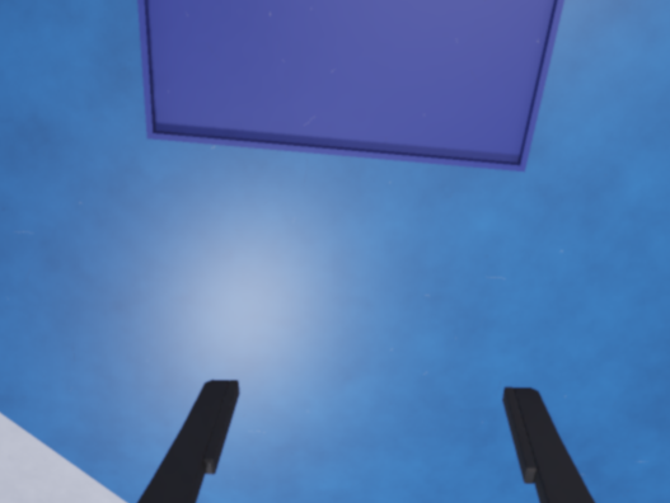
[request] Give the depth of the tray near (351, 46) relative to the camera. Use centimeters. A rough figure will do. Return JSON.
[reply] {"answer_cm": 37}
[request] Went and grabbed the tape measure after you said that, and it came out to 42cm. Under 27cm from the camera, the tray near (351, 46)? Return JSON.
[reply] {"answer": false}
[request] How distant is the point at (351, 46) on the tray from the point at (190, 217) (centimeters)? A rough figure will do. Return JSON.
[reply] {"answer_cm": 19}
